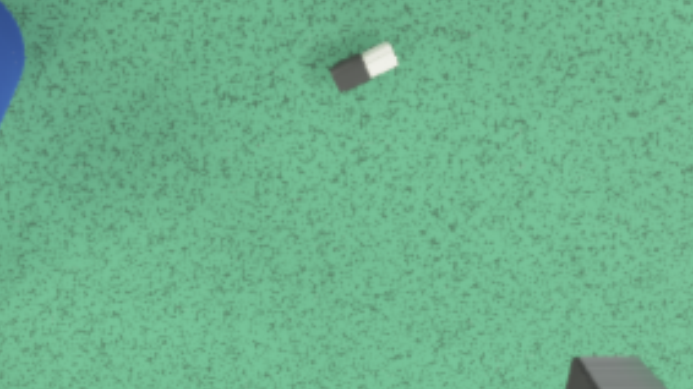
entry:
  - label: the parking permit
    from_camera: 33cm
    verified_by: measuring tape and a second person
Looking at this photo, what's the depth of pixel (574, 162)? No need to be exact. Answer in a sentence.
I'd say 55cm.
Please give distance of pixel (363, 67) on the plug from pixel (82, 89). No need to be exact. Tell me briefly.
Estimated: 15cm.
